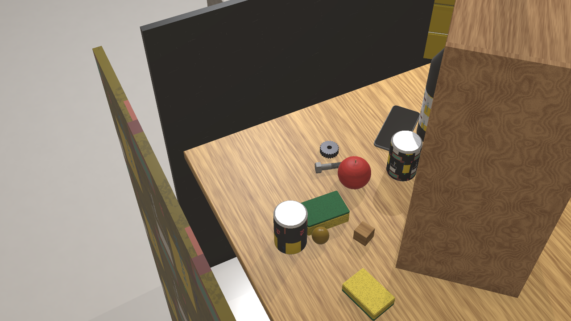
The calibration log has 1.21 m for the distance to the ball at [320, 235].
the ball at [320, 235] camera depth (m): 1.21
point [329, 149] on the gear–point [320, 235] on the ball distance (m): 0.23
